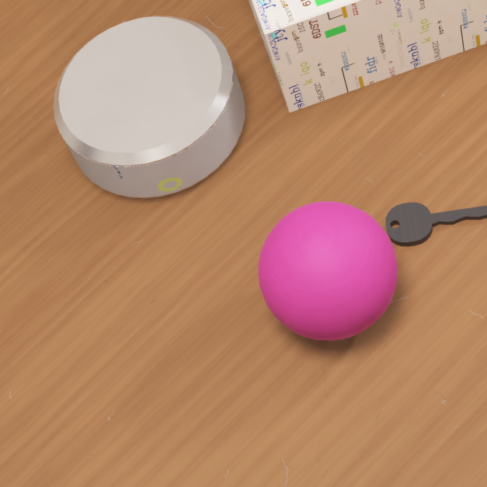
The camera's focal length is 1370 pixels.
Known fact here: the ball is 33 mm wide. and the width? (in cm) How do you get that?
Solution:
Physical size ≈ 3.3 cm (as stated)
So the width is 3.3 cm.
